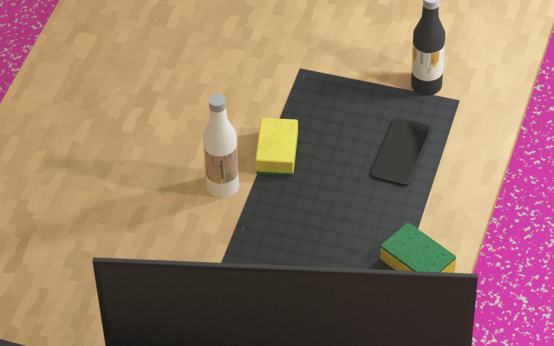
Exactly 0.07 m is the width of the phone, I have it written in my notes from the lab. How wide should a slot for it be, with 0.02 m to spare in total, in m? 0.09
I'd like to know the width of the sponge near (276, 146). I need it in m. 0.07
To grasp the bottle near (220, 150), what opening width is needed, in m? 0.05
